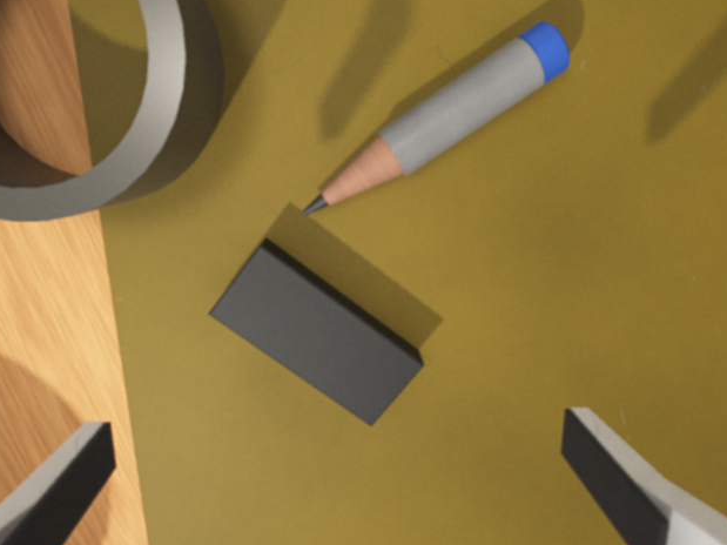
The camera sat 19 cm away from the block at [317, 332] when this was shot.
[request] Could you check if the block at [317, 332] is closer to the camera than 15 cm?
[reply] No.
